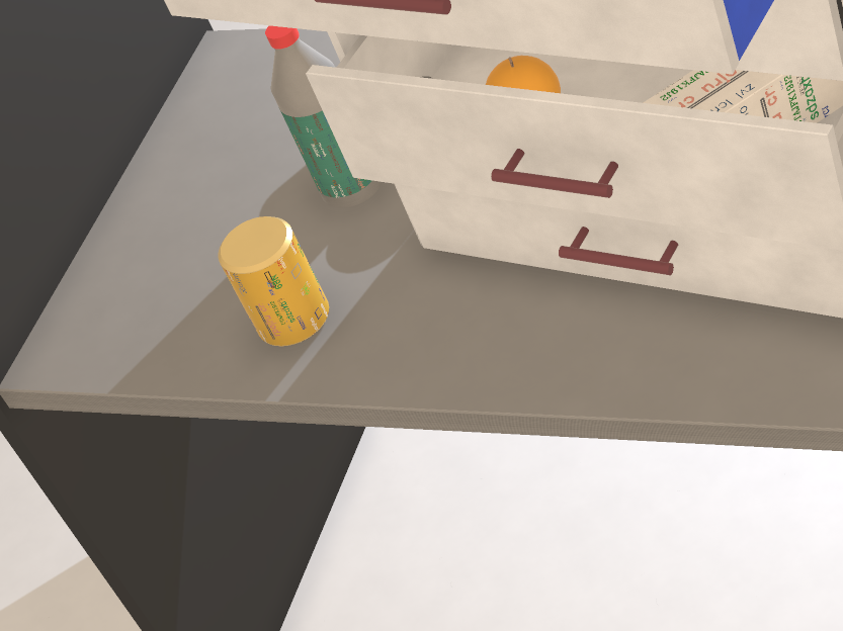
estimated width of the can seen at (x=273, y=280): 0.07 m.
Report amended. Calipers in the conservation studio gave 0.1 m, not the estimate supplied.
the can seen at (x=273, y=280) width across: 0.1 m.
